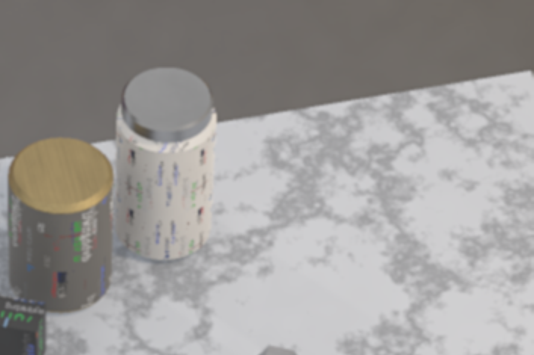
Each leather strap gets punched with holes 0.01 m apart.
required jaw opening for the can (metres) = 0.07
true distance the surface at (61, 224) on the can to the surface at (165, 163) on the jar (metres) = 0.09
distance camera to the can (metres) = 2.71
